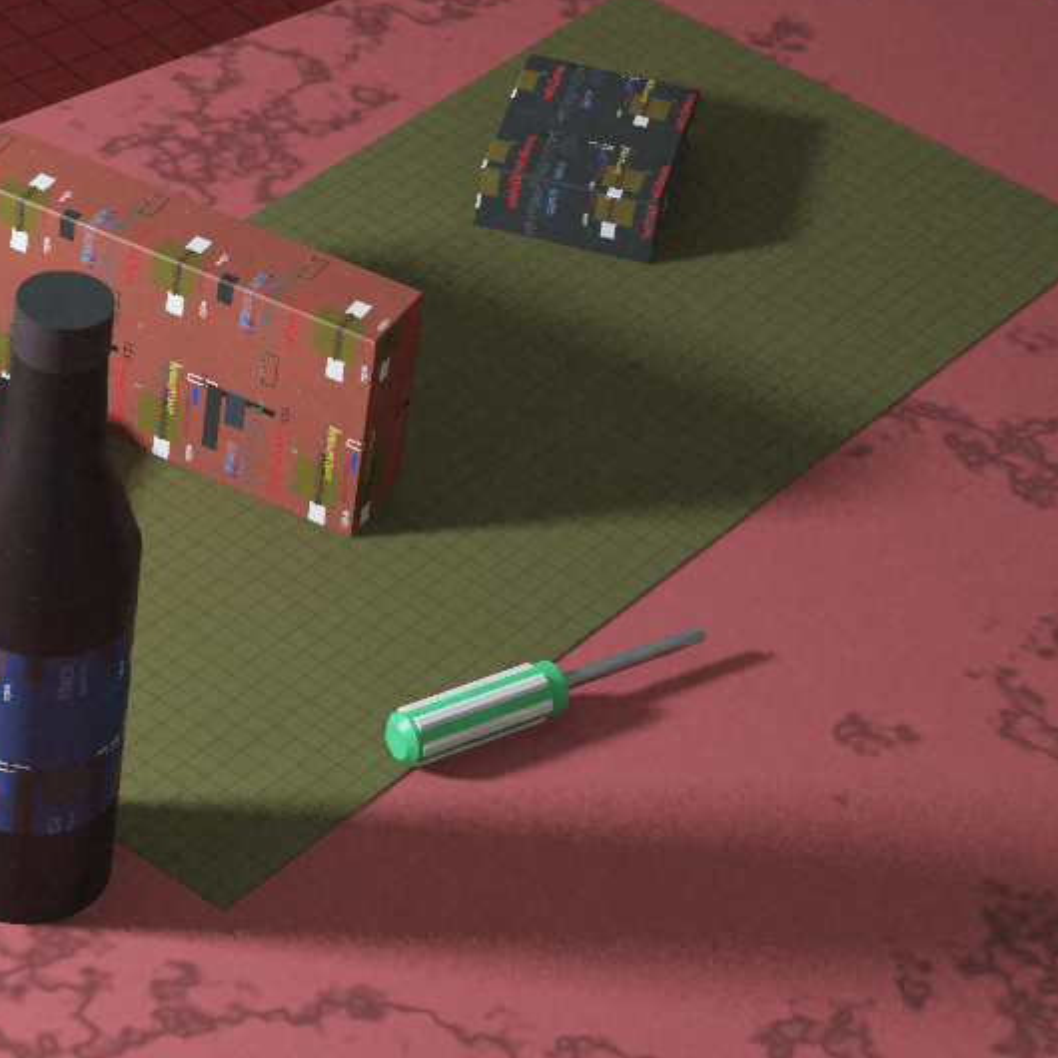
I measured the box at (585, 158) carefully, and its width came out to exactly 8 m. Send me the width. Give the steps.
8 m can't be right, so I'll go by the picture.
Distance ≈ 179.5 cm
Endpoints: (495, 136), (678, 178)
Apparent span = sqrt((678 - 495)^2 + (178 - 136)^2) = 188 px
Focal length ≈ 4480 px
Physical span = distance * apparent span / focal length = 179.5 * 188 / 4480 = 7.5 cm
